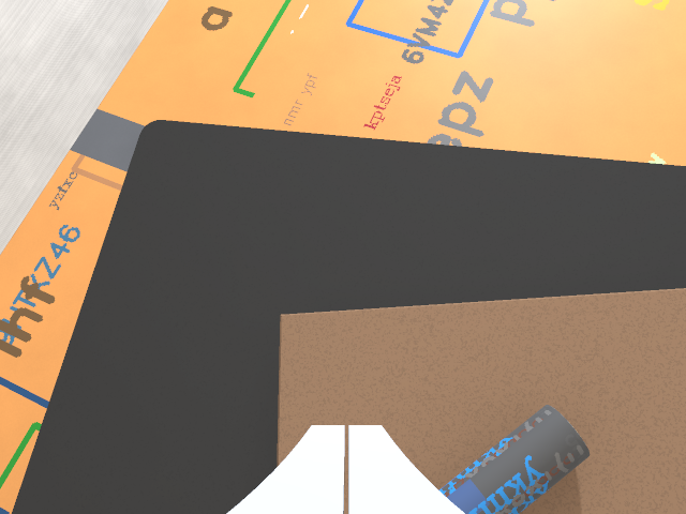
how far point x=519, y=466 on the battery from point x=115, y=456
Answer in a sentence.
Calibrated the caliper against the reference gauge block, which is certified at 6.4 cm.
It's about 20.7 cm.
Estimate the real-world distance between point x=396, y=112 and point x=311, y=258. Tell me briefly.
roughly 9.6 cm
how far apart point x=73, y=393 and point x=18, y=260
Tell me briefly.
Just about 8.6 cm.
